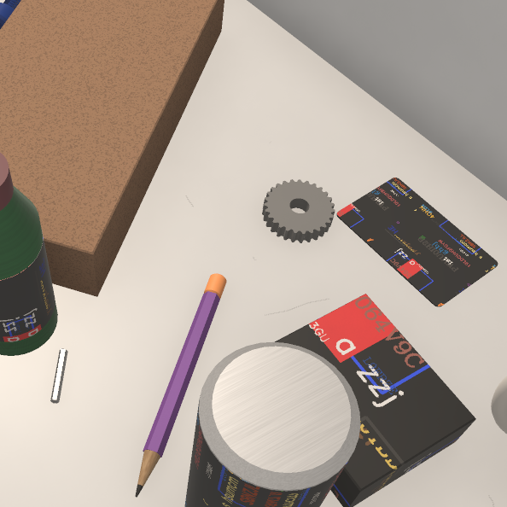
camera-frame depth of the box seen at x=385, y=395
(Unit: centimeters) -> 35.8 cm.
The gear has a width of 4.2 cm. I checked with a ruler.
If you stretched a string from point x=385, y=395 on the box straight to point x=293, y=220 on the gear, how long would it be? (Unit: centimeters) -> It comes to 13 cm.
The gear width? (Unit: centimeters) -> 4.2 cm wide.
